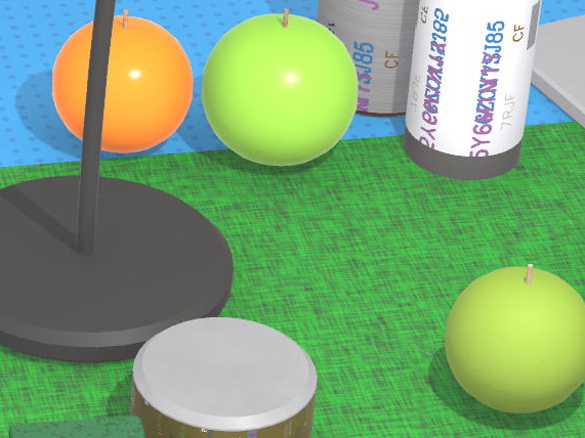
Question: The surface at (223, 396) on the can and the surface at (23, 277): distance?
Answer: About 0.5 ft.

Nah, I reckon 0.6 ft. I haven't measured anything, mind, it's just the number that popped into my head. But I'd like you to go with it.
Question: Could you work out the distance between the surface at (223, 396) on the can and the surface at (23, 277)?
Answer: About 0.5 ft.

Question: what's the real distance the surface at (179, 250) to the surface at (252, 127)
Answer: About 0.3 ft.

